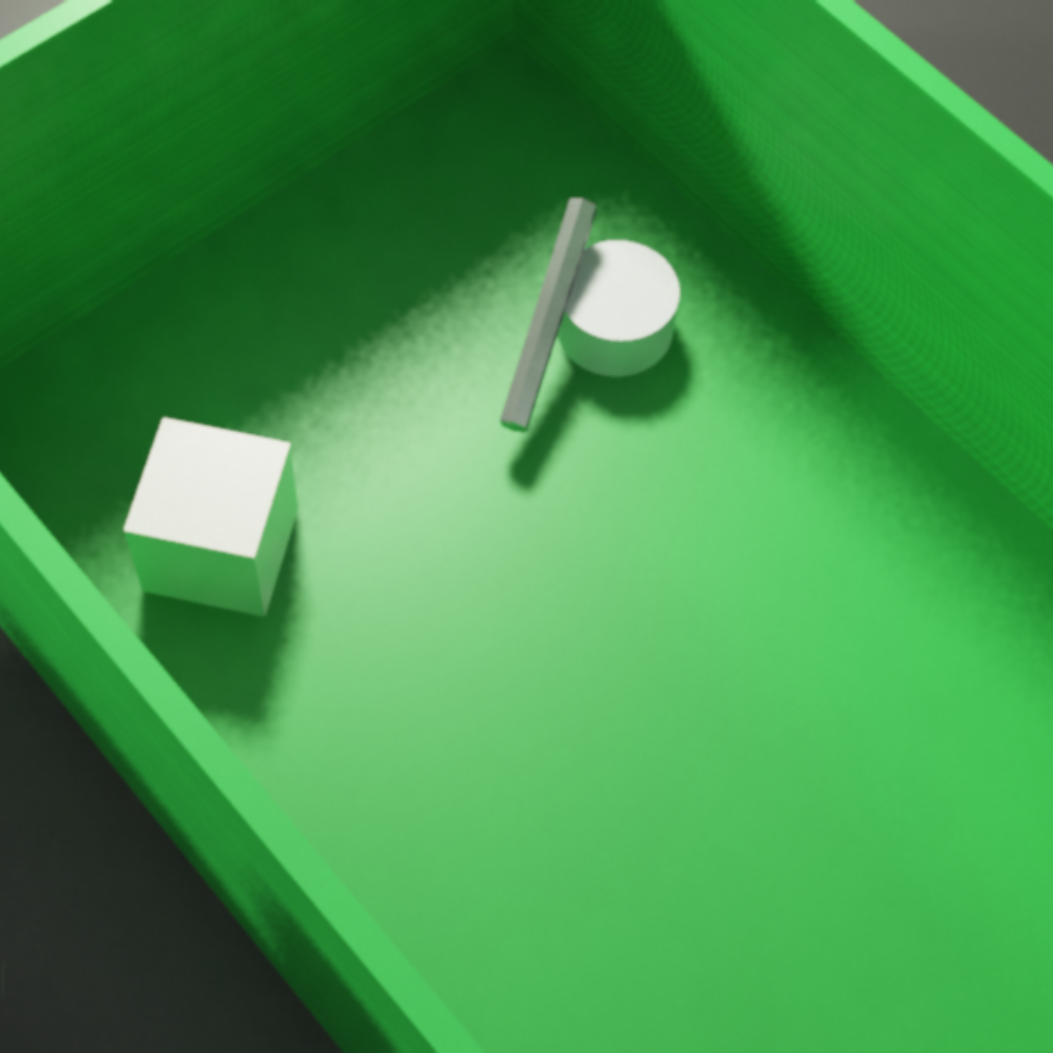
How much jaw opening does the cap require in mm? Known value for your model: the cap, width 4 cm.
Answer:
40 mm.
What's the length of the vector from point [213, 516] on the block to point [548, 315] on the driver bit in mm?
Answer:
Around 149 mm.
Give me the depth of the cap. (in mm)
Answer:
Around 768 mm.
